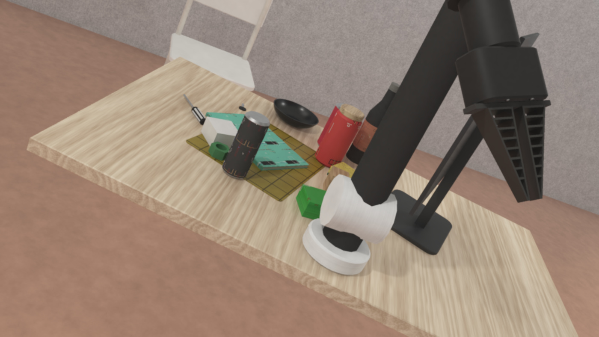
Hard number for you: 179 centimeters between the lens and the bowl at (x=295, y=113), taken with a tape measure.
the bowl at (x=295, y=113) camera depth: 179 centimeters
